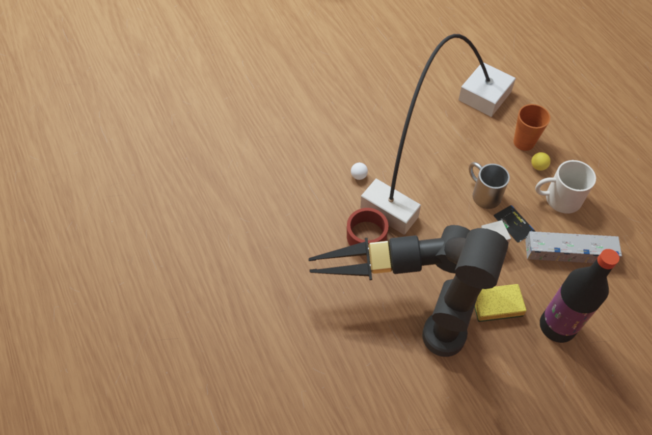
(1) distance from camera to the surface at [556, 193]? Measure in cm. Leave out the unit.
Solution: 144.8
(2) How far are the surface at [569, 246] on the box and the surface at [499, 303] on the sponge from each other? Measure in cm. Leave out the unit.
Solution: 20.7
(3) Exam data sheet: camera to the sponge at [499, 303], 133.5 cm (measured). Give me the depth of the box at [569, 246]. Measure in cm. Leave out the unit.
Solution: 139
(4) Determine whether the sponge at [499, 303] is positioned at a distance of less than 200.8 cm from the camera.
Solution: yes
